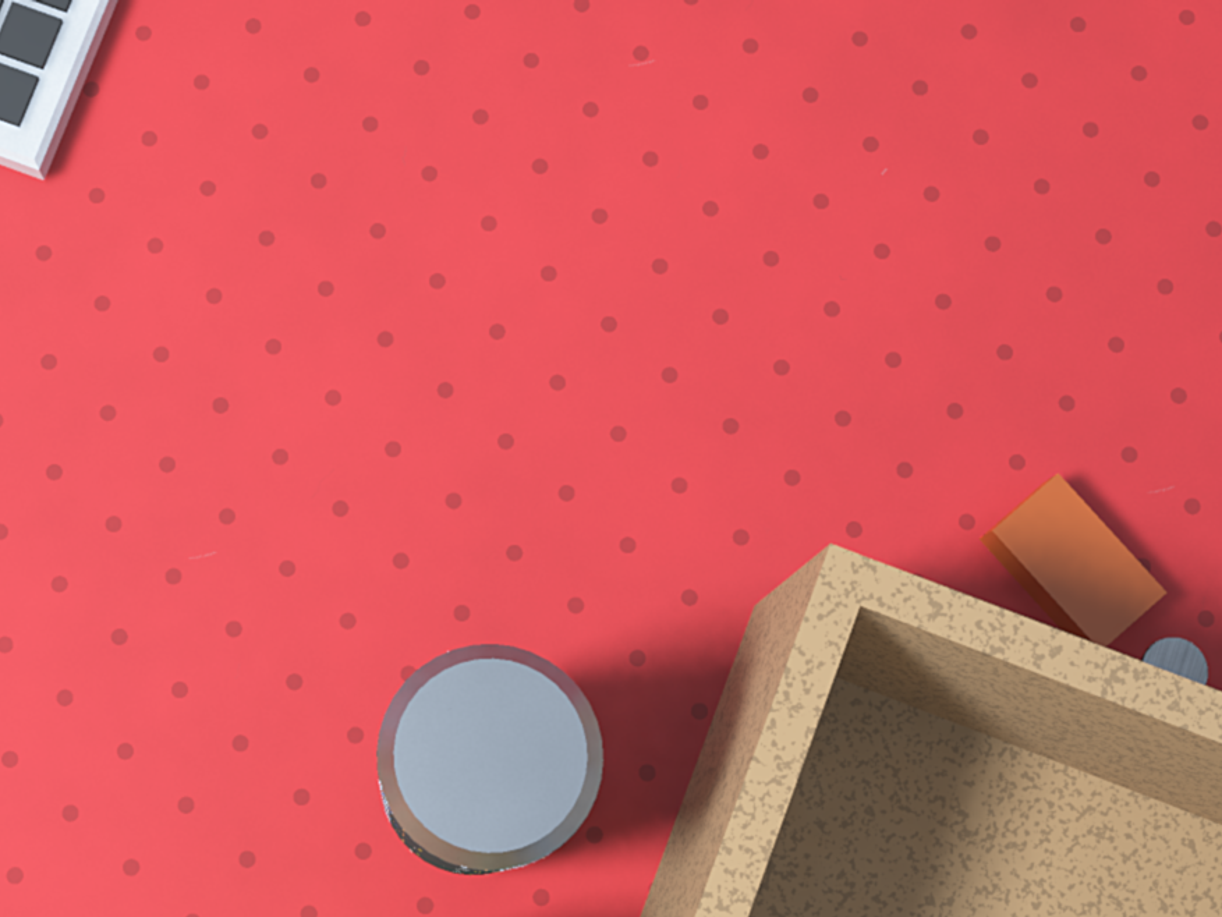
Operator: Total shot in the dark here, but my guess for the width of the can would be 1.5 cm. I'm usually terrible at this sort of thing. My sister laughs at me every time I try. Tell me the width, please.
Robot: Approximately 5.2 cm.
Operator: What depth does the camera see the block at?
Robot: Approximately 65.8 cm.
